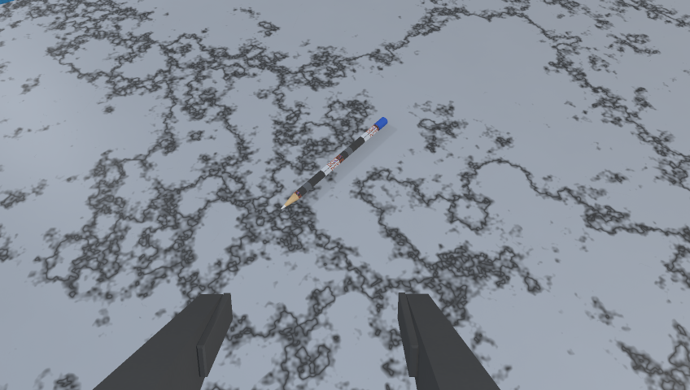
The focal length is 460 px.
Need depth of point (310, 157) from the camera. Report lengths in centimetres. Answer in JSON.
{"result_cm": 39.1}

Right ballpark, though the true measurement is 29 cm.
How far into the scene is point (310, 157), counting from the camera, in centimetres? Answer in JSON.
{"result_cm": 29}

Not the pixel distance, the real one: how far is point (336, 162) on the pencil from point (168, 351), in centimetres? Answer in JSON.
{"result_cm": 20.9}

